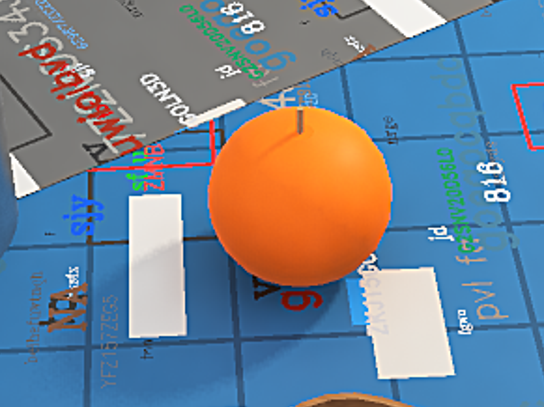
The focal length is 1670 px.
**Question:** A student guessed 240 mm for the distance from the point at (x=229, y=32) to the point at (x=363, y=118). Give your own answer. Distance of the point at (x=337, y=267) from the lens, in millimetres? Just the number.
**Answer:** 563

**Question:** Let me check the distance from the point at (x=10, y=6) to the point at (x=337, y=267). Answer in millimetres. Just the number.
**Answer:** 228

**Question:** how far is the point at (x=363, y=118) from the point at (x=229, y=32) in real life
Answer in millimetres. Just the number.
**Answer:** 78

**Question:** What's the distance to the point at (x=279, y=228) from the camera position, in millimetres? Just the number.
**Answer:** 550

